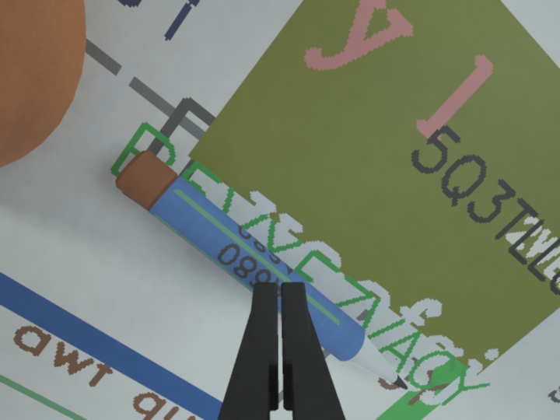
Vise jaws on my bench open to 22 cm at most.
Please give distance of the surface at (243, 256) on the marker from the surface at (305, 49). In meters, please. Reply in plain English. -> Going straight from the surface at (243, 256) on the marker to the surface at (305, 49) covers 0.059 metres.
